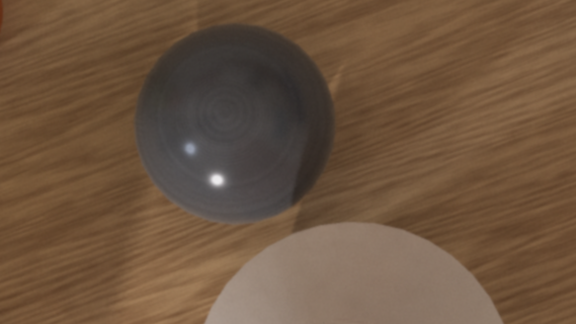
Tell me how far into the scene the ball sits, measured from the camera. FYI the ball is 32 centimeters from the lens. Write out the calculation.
Distance ≈ 32.0 cm (given)
There's nothing to calculate: the depth is 32.0 cm.
